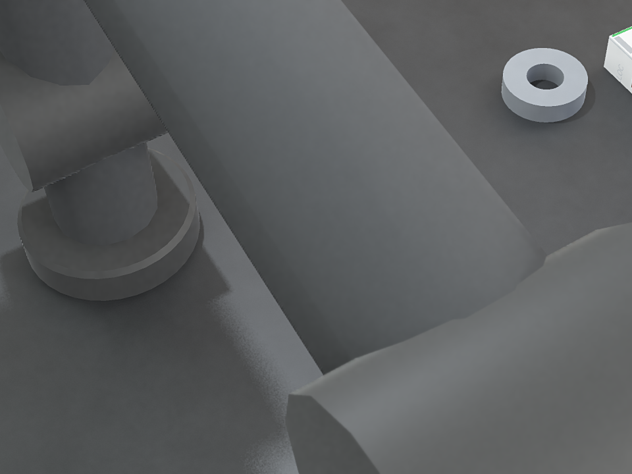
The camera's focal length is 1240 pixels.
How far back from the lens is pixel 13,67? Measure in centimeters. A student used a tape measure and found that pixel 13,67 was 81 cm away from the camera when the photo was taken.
81 cm.
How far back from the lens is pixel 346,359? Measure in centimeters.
37 cm.
